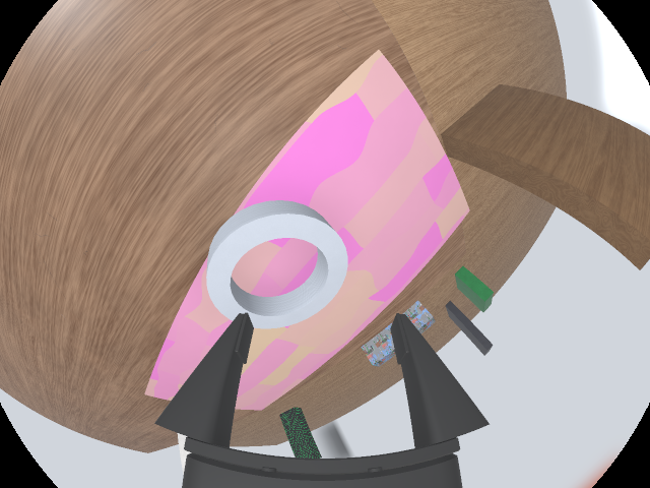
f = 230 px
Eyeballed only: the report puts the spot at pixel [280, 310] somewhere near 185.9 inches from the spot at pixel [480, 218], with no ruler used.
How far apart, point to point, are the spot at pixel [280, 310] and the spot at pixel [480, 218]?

The Euclidean distance from the spot at pixel [280, 310] to the spot at pixel [480, 218] measures 85.5 inches.

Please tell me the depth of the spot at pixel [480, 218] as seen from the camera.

In camera coordinates, the spot at pixel [480, 218] has a depth of 68.5 inches.

